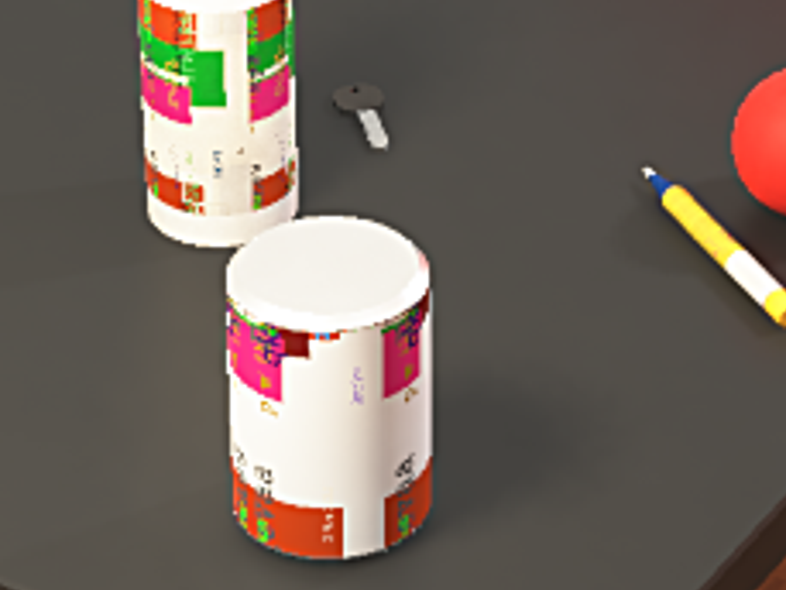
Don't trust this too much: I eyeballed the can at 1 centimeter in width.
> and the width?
About 7 centimeters
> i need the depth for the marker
About 171 centimeters
